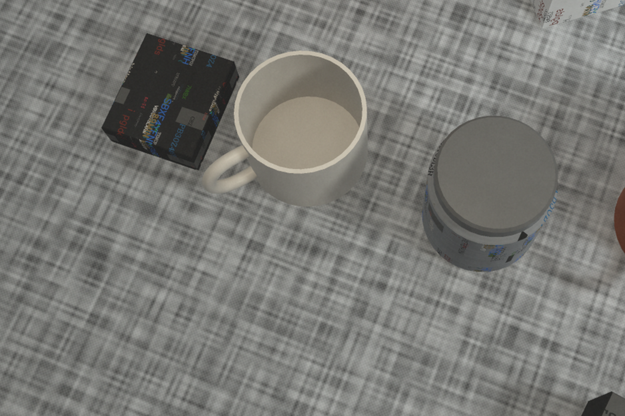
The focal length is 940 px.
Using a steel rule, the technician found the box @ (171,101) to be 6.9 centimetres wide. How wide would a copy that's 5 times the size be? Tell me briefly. Going by the figure you gave, it's 34.5 centimetres.
